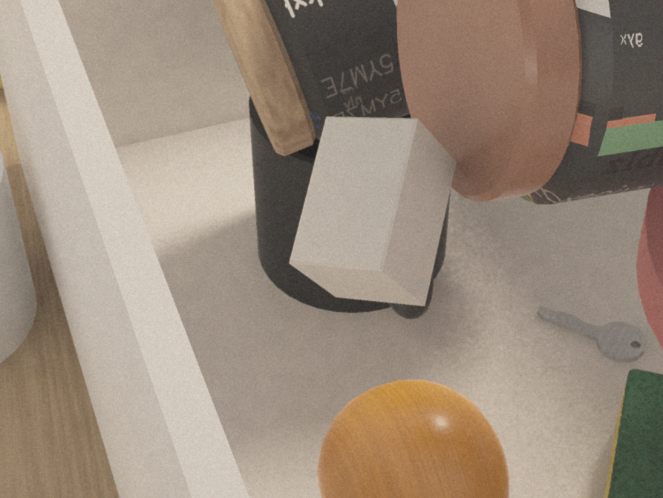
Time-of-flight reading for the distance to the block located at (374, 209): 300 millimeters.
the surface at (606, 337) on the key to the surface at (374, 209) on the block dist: 227 millimeters.
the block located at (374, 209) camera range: 300 millimeters.
